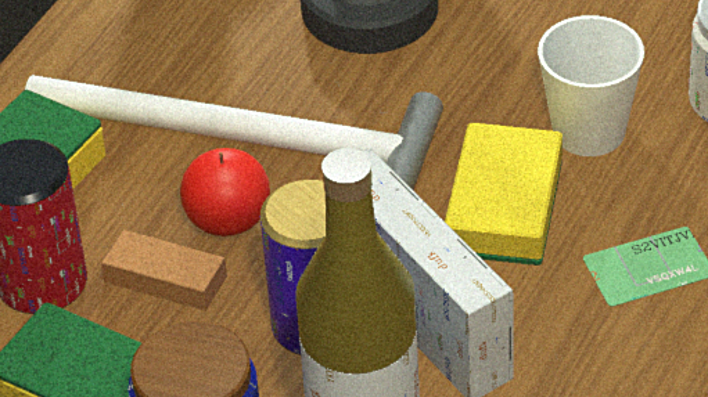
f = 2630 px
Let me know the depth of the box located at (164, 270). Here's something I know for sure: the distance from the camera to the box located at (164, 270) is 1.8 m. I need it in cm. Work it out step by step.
Distance from the camera: about 180.0 cm (your figure)
No estimate is needed, so the answer is 180.0 cm.
